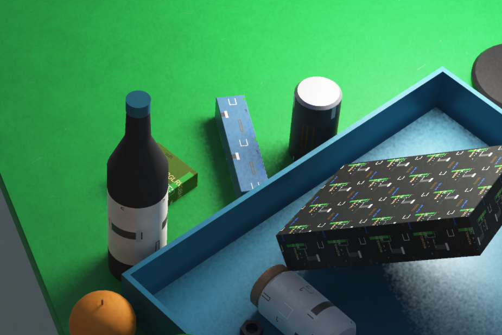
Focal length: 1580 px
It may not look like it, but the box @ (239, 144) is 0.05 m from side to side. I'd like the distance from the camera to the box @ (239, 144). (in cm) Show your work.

Actual span = 5.0 cm (as stated)
Opposite edges: (224, 149), (257, 140)
Span in the image = √((257 - 224)² + (149 - 140)²) = 34 px
Depth = focal length · actual span / span in the image = 1580 · 5.0 / 34 = 232.4 cm
